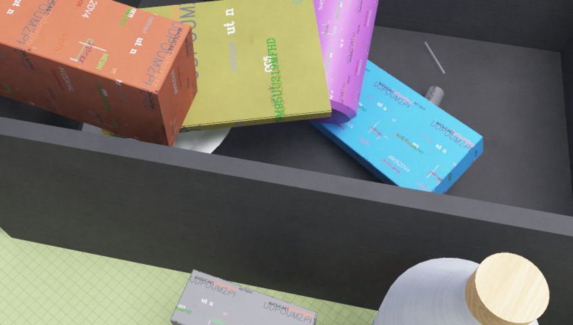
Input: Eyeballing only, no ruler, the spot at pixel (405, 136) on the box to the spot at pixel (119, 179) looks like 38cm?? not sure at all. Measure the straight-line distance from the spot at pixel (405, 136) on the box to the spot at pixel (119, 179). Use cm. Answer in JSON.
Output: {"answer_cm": 29.8}
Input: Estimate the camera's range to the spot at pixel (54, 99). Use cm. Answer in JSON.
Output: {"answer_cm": 43.5}
